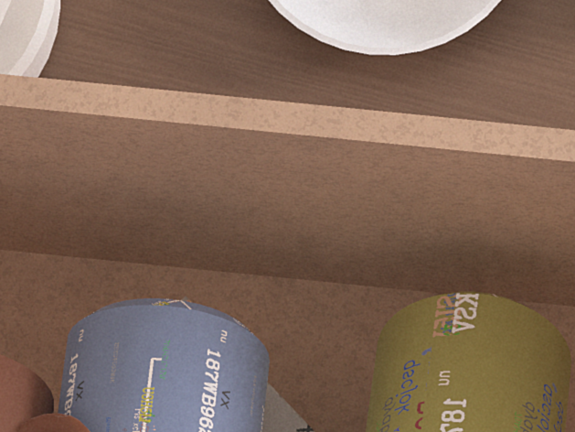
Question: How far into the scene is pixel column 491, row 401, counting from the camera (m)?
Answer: The depth of pixel column 491, row 401 is 1.58 metres.

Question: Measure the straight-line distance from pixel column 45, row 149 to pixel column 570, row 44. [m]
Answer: The vector from pixel column 45, row 149 to pixel column 570, row 44 has a length of 0.29 metres.

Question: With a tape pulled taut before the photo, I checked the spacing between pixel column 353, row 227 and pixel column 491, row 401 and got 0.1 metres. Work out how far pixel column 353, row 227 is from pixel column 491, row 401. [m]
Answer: Taking depth into account, pixel column 353, row 227 and pixel column 491, row 401 are 0.1 metres apart.

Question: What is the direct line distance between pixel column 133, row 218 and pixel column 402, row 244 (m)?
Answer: The segment joining pixel column 133, row 218 and pixel column 402, row 244 has a length of 0.11 metres.

